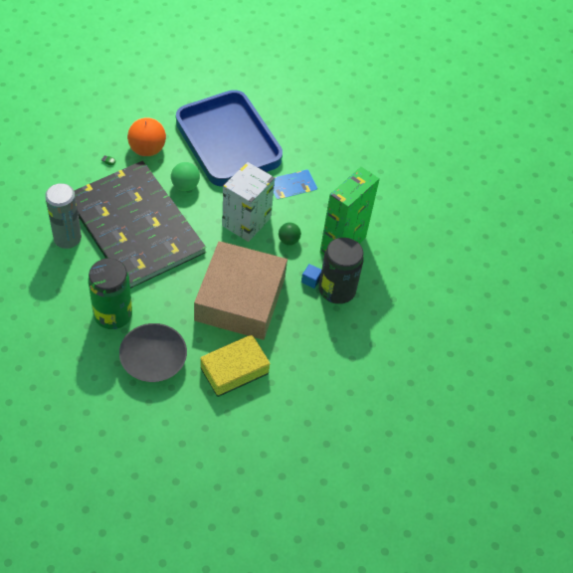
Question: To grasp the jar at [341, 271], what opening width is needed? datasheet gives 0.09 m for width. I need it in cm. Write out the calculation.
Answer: True span ≈ 9.0 cm (as stated)
There's nothing to calculate: the width is 9.0 cm.
